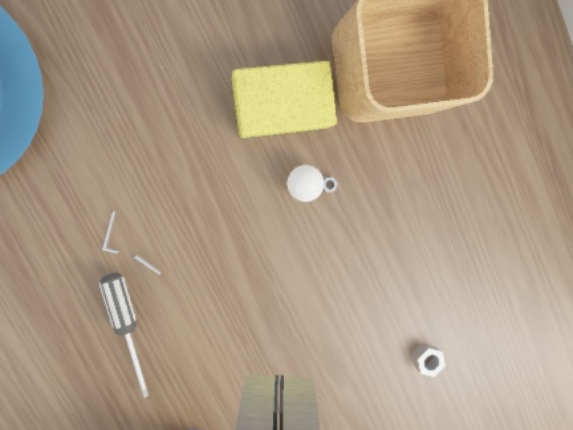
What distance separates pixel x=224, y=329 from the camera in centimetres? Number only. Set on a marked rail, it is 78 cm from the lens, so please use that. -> 78
